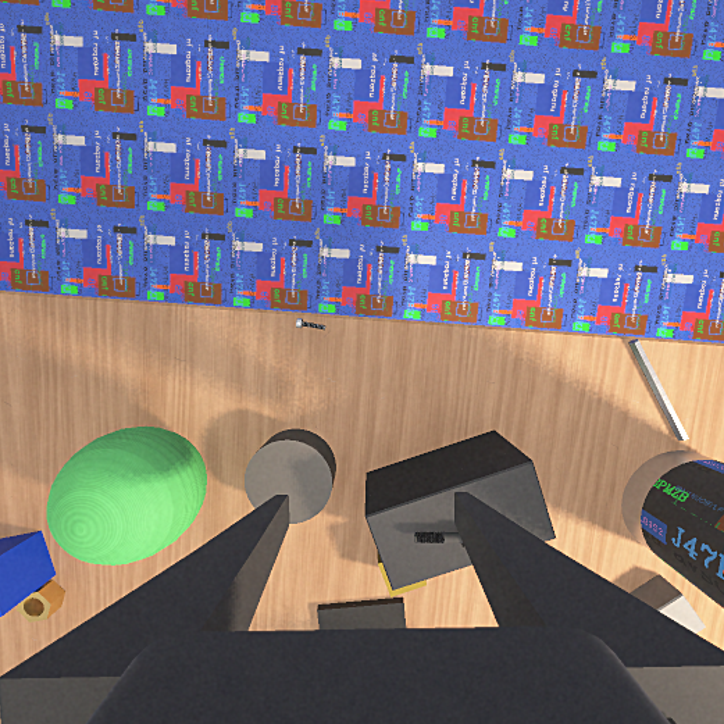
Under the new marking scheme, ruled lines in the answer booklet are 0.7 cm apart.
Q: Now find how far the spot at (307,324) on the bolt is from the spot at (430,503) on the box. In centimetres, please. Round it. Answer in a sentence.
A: The straight-line distance between the spot at (430,503) on the box and the spot at (307,324) on the bolt is 12 cm.
